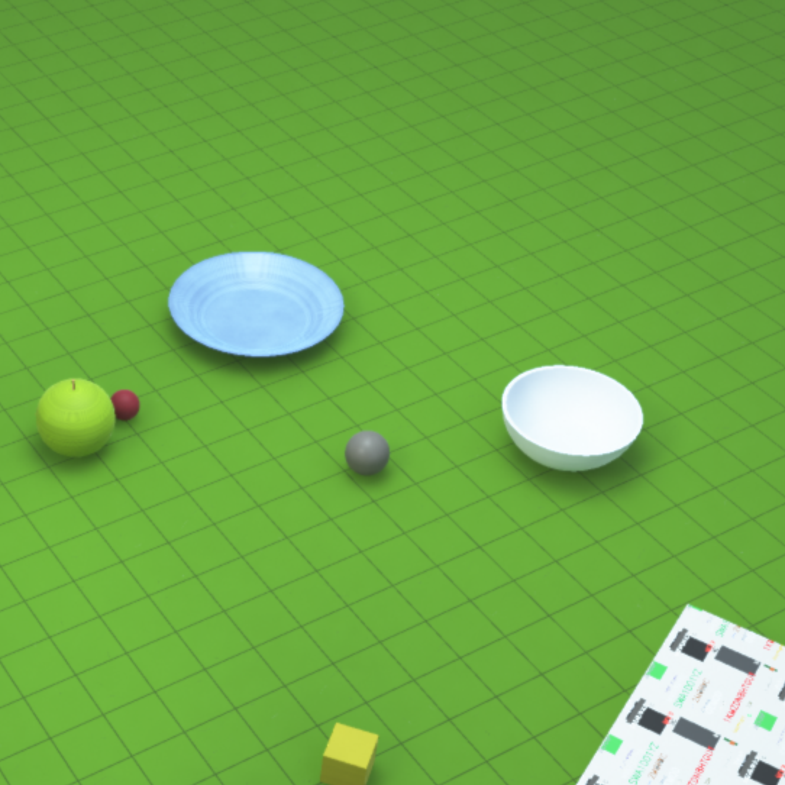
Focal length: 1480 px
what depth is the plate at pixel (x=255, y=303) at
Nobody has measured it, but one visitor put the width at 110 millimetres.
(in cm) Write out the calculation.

Real size ≈ 17.1 cm
Opposite edges: (170, 304), (342, 304)
Size in the image = 342 − 170 = 172 px
Depth = focal length × real size ÷ size in the image = 1480 × 17.1 ÷ 172 = 147.1 cm
